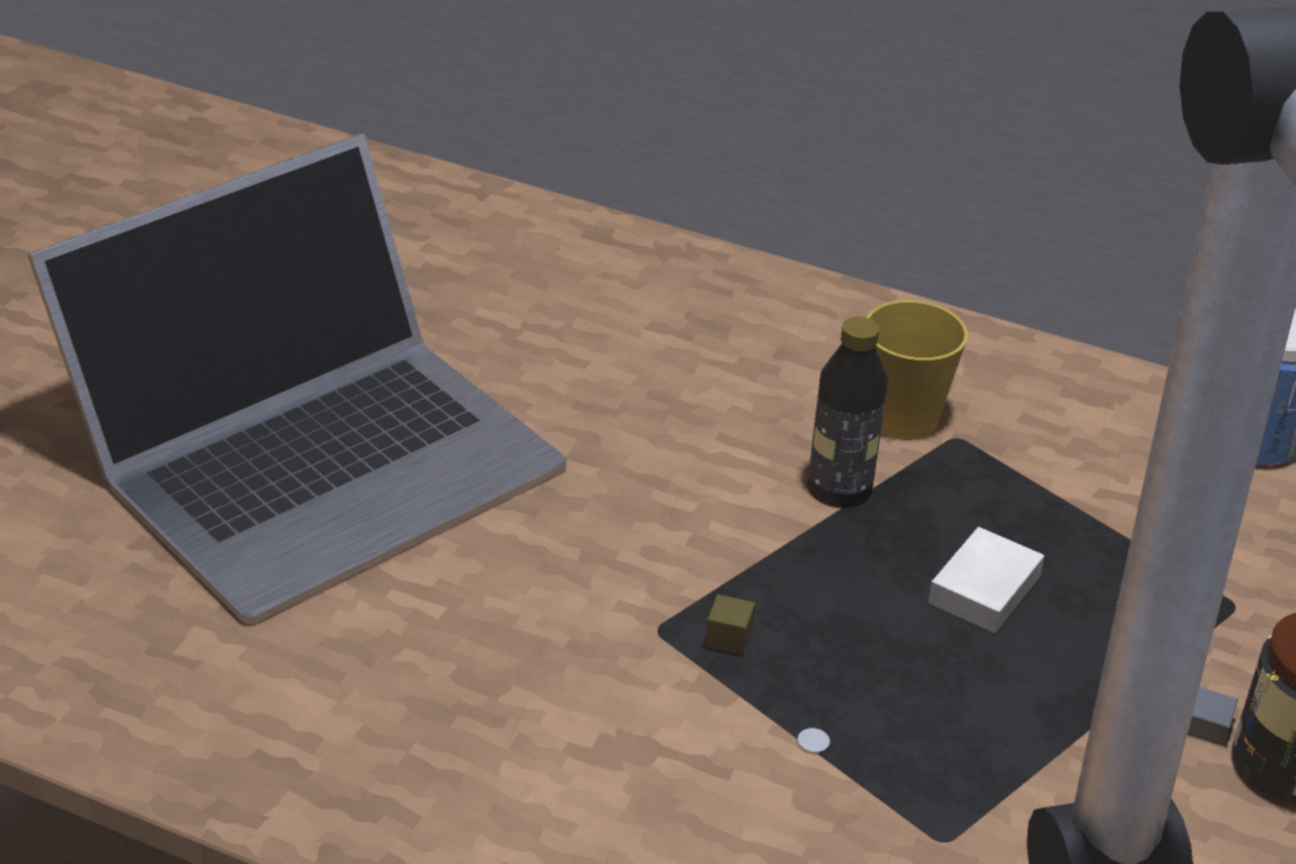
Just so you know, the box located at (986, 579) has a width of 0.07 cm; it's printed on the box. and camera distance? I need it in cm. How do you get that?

0.07 cm can't be right, so I'll go by the picture.
Real size ≈ 6.6 cm
Edges: (948, 562), (1024, 596)
Apparent size = √((1024 - 948)² + (596 - 562)²) = 83 px
Focal length ≈ 2130 px
Depth = focal length × real size / apparent size = 2130 × 6.6 / 83 = 169.4 cm
